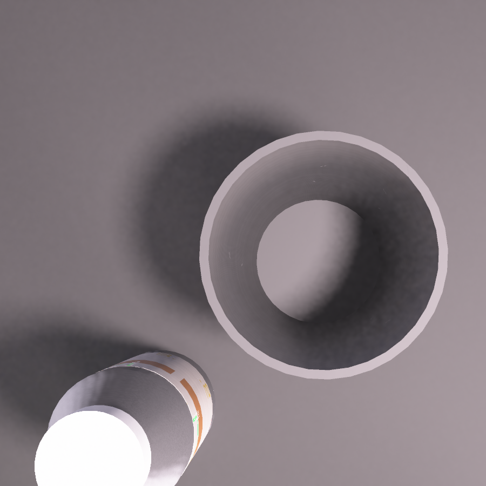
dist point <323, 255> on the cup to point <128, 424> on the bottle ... 15.6 centimeters
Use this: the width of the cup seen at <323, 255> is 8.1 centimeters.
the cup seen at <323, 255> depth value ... 41.1 centimeters
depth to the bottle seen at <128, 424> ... 27.4 centimeters
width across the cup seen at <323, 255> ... 8.1 centimeters
